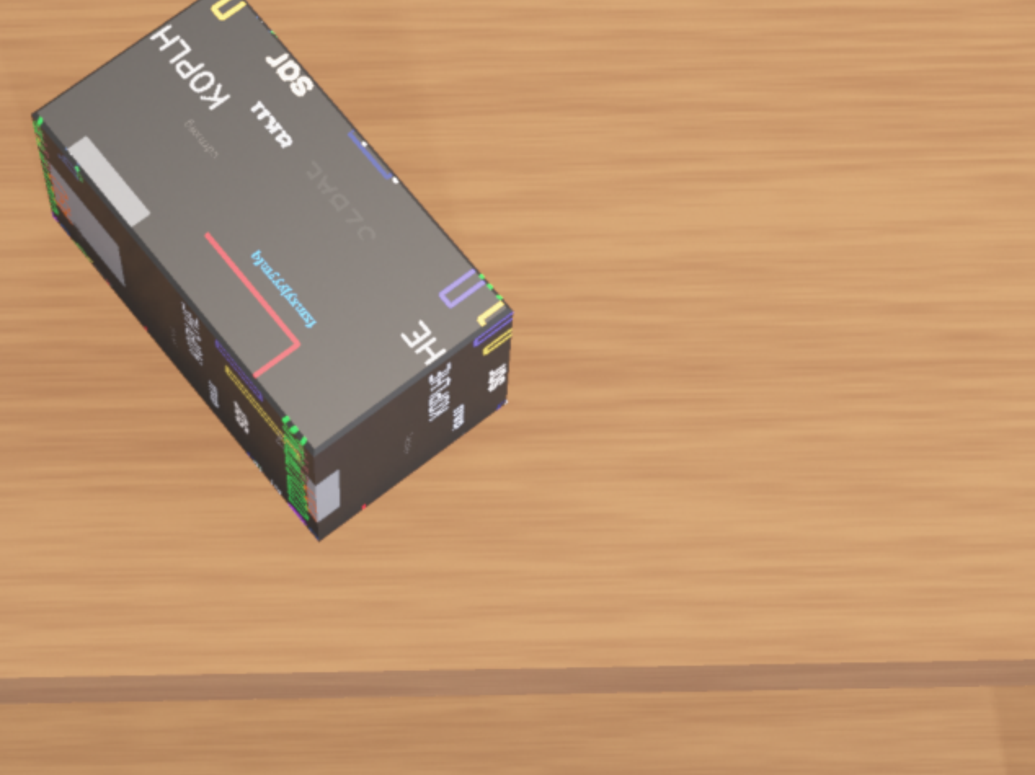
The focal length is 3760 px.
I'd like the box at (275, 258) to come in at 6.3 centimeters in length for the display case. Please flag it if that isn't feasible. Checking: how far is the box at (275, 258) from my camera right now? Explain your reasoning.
Real size ≈ 8.5 cm
Opposite edges: (115, 58), (437, 452)
Apparent size = √((437 − 115)² + (452 − 58)²) = 509 px
Distance from the camera = focal length × real size / apparent size = 3760 × 8.5 / 509 = 62.8 cm
